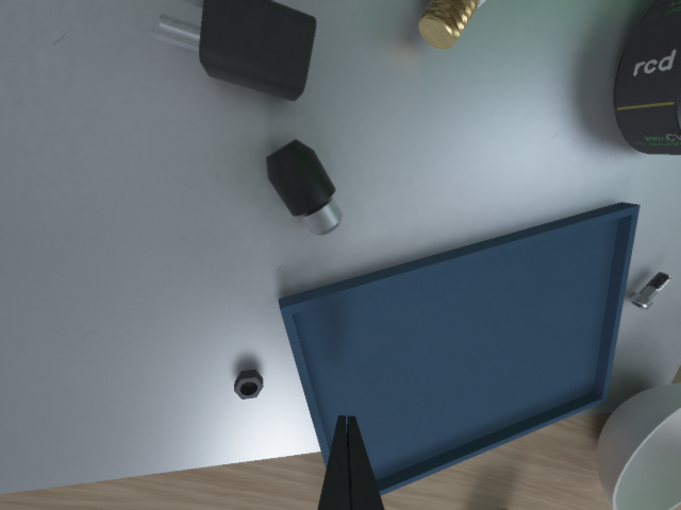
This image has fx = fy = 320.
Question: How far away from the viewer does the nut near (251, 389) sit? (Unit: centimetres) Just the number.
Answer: 16.9

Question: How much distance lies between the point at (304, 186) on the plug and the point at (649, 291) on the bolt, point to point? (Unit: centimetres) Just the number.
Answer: 25.5

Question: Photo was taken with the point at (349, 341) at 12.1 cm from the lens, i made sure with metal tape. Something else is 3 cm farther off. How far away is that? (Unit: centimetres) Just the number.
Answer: 15.1

